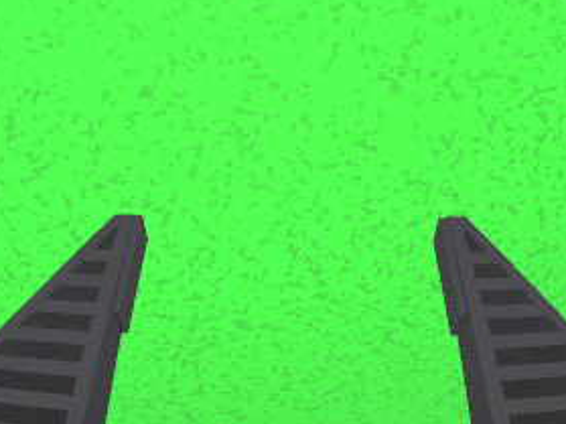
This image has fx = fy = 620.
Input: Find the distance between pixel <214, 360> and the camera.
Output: 293 millimetres
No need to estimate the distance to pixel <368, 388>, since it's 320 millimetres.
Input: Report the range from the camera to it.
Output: 320 millimetres
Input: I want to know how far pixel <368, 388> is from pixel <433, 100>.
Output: 169 millimetres
